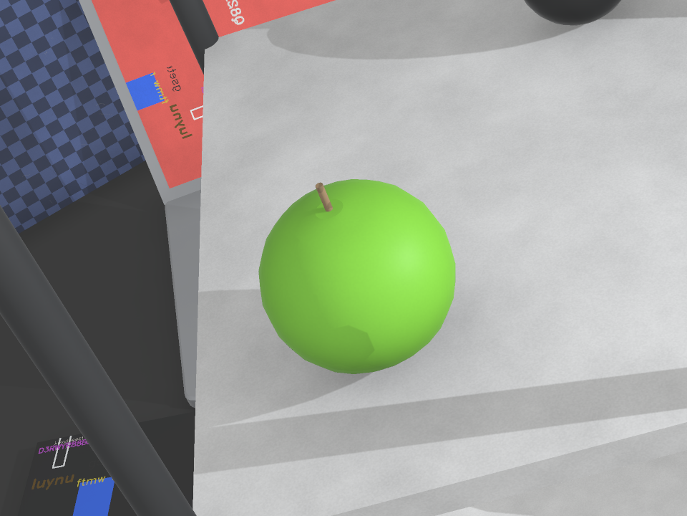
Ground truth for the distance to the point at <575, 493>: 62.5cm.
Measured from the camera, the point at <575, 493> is 62.5cm away.
